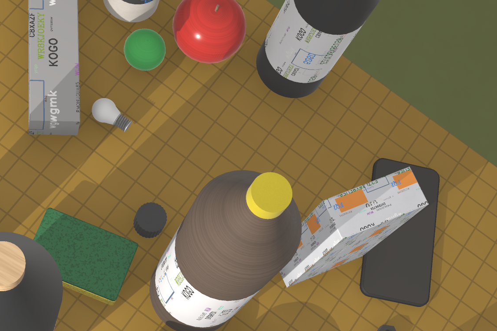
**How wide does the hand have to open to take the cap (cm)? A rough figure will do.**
3 cm

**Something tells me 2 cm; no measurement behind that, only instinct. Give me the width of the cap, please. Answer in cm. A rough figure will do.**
3 cm

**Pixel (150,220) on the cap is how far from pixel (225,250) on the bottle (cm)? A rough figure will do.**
25 cm

